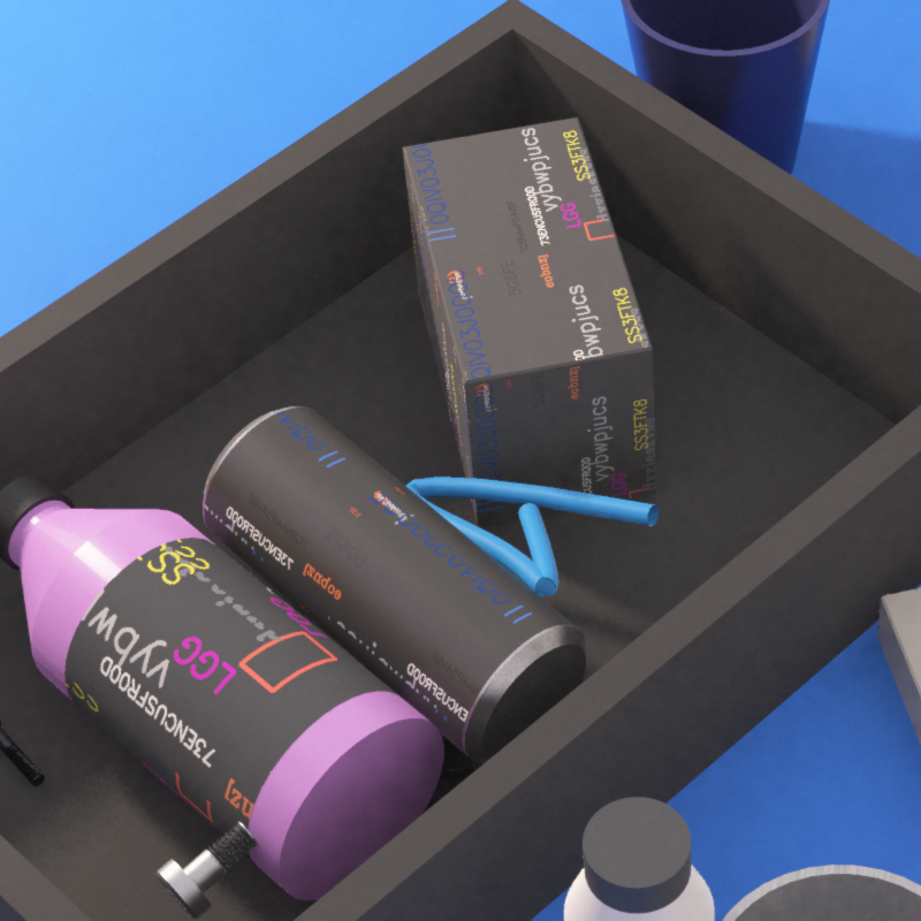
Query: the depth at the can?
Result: 93.5 centimeters
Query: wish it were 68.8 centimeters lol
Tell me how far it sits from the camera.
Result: 93.5 centimeters
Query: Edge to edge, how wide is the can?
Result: 5.2 centimeters
